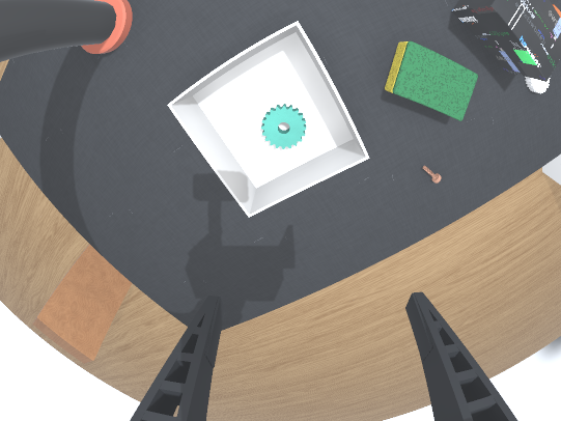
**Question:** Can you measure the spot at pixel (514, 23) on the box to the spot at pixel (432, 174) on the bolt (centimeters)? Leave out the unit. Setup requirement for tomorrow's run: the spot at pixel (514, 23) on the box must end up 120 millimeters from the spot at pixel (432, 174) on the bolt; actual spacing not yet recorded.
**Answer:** 25.1

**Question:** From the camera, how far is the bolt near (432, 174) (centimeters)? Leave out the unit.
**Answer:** 36.9

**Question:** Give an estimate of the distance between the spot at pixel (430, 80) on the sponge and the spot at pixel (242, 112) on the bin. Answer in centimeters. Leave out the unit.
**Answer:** 24.3

